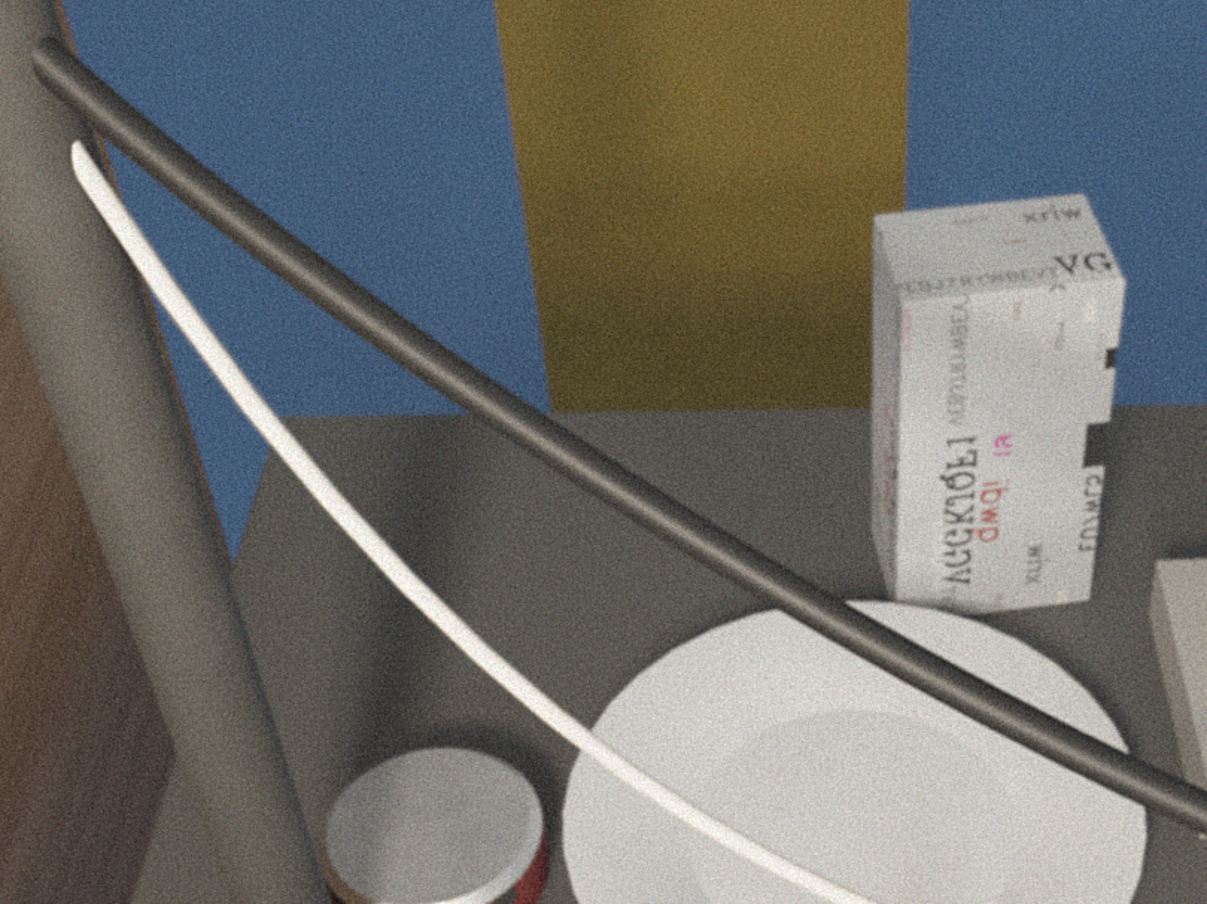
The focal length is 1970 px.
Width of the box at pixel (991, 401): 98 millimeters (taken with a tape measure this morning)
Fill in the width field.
98 millimeters
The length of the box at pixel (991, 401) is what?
approximately 182 millimeters
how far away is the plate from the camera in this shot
approximately 787 millimeters
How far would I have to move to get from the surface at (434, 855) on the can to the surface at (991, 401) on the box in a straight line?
approximately 282 millimeters
